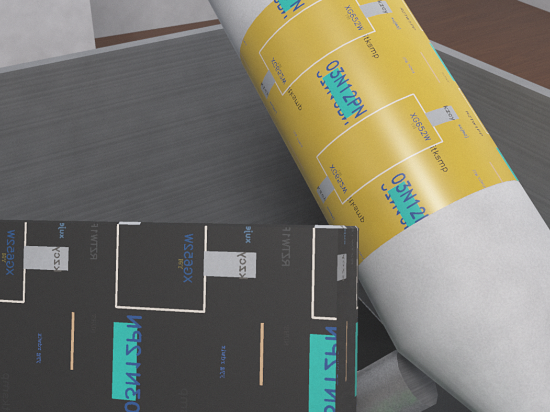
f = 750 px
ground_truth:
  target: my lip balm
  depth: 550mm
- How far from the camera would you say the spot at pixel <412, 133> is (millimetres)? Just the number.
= 282
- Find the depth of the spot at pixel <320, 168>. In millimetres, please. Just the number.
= 301
